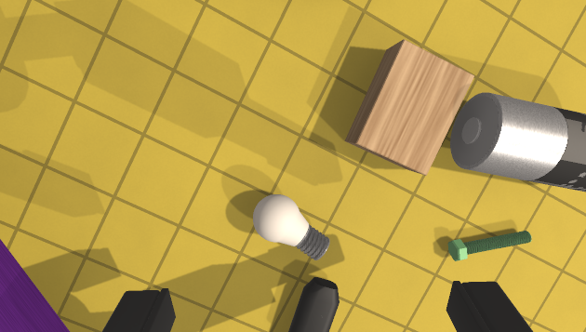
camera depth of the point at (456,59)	15.4 cm
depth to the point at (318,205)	15.7 cm
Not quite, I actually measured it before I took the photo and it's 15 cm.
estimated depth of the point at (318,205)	15 cm
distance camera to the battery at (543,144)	12.2 cm
